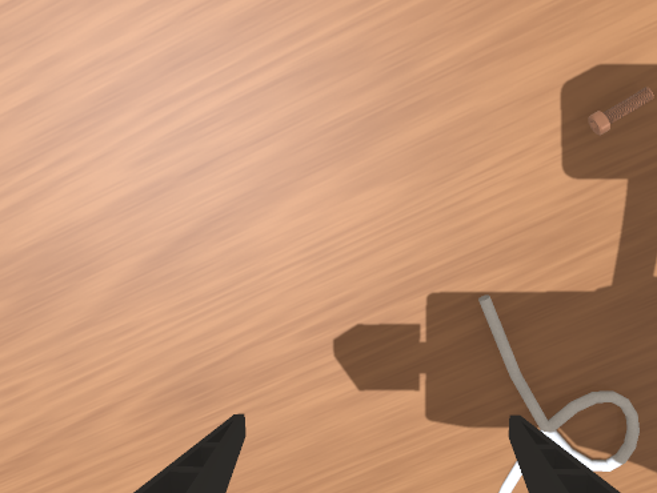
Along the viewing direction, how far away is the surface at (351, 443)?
25.4cm

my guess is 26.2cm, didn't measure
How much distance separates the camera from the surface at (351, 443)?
25.4cm

